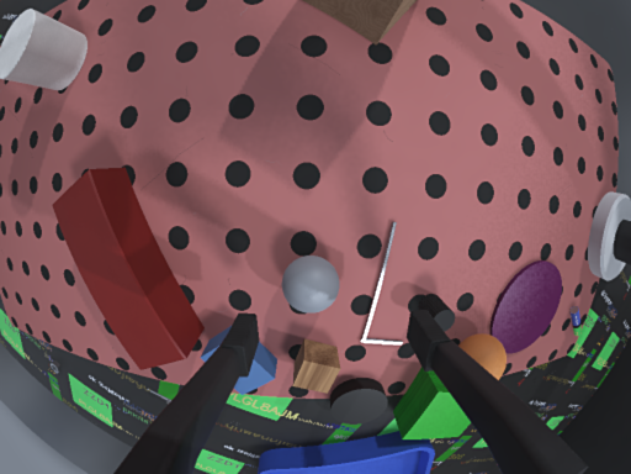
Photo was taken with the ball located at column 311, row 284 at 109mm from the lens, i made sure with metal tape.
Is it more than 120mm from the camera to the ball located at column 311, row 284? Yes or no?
No
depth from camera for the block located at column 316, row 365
About 126mm
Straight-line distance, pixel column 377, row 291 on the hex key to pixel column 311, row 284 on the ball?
About 44mm
